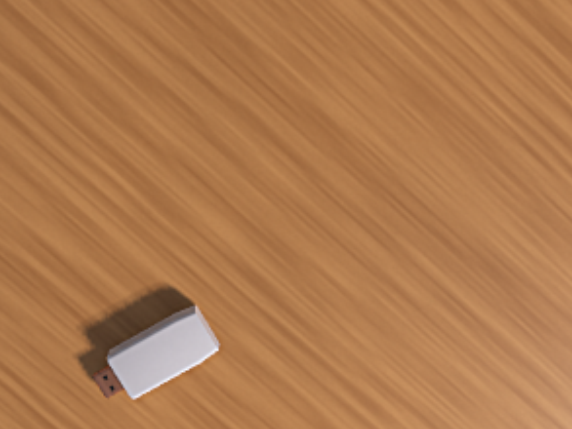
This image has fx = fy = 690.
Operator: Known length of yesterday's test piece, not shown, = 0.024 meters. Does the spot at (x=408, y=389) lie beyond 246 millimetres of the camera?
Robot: no
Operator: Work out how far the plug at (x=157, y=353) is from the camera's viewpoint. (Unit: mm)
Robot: 193
